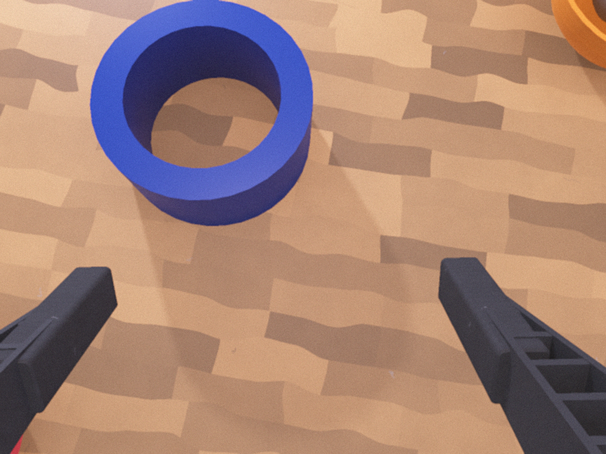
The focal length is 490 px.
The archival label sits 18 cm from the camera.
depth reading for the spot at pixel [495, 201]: 27.3 cm
